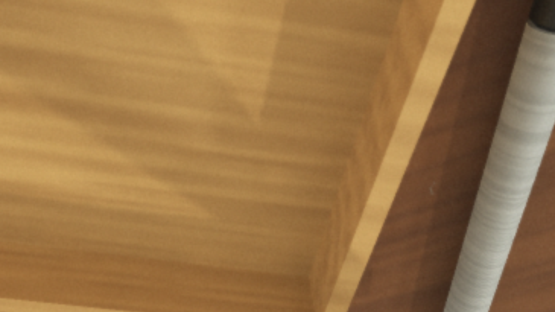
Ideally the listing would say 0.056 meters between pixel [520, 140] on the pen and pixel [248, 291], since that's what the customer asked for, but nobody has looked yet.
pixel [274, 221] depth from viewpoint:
0.115 meters
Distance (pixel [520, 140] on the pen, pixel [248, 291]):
0.058 meters
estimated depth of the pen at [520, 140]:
0.102 meters
